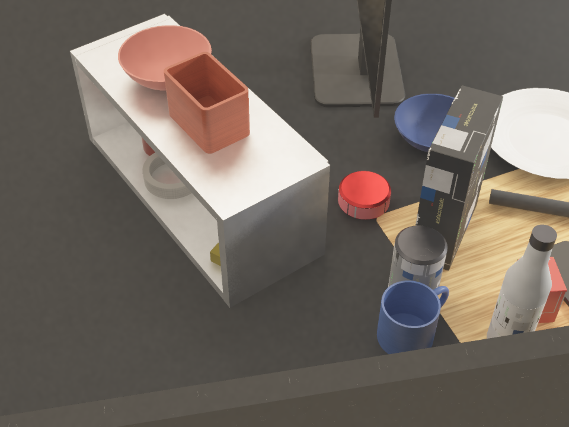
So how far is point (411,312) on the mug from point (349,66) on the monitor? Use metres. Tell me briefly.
Looks like 0.59m.
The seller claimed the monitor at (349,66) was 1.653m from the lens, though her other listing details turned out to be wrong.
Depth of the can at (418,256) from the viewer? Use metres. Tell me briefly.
Close to 1.179m.
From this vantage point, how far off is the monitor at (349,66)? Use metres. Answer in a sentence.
It's roughly 1.637m from the lens.
